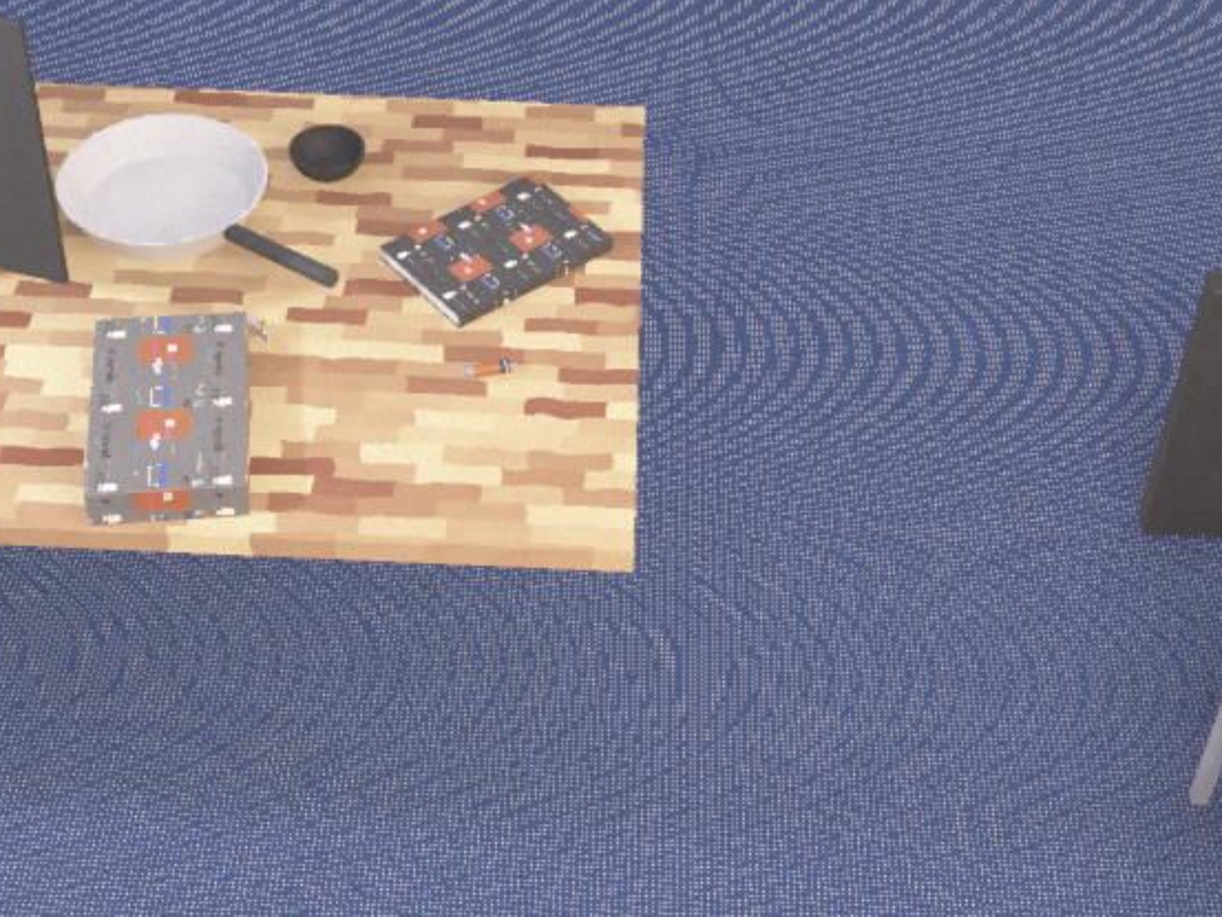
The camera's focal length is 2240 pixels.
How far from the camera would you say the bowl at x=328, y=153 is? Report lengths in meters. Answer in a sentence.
The range from the camera to the bowl at x=328, y=153 is 2.66 meters.
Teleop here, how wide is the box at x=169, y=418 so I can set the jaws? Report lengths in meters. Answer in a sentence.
Measured across, the box at x=169, y=418 comes to 0.16 meters.
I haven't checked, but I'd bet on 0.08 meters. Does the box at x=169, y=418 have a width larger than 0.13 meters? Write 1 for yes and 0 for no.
1
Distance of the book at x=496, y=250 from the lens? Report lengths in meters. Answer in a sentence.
The range from the camera to the book at x=496, y=250 is 2.52 meters.
